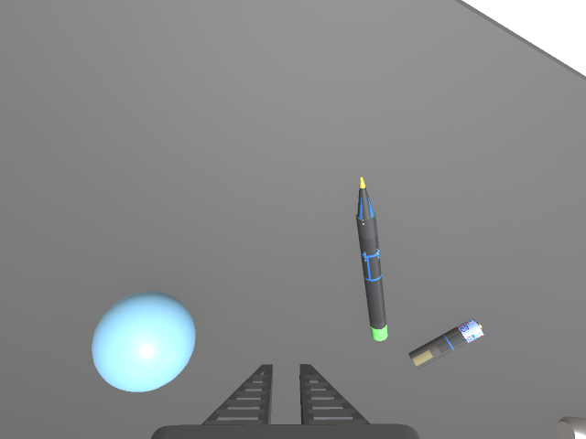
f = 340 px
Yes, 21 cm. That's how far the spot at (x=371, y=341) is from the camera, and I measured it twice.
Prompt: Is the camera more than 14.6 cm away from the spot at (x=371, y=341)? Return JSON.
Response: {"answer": true}

